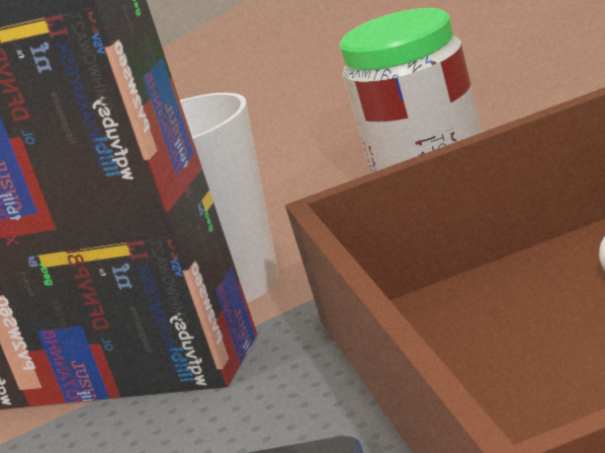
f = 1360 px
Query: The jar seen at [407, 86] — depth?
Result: 0.826 m
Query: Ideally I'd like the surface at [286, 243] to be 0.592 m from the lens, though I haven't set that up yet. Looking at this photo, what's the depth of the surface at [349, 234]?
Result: 0.742 m
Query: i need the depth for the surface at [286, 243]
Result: 0.884 m
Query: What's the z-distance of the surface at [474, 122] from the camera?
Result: 0.857 m
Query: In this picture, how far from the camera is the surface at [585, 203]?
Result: 0.774 m
